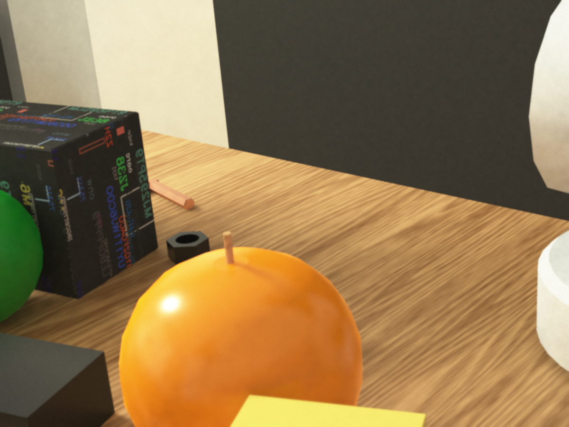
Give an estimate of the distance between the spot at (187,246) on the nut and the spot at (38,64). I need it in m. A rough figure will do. 2.3 meters
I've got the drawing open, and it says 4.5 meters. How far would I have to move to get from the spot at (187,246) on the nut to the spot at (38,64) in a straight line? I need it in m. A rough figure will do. 4.5 meters
